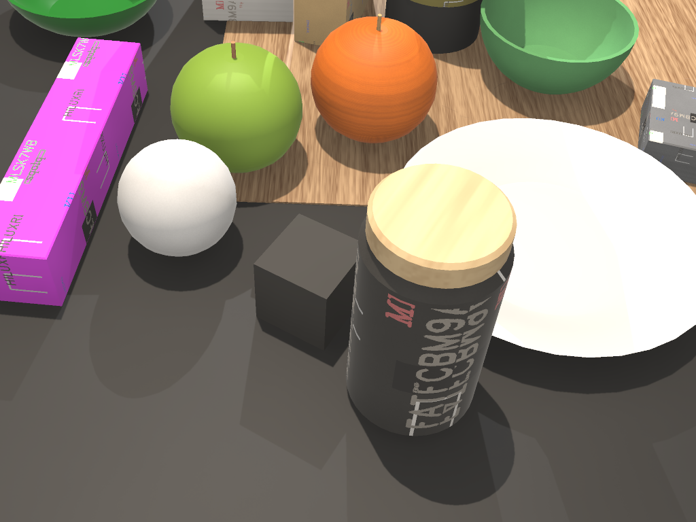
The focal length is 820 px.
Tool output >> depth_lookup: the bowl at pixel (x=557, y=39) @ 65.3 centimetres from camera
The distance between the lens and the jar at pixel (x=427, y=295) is 33.5 centimetres.
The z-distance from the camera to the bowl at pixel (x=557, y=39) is 65.3 centimetres.
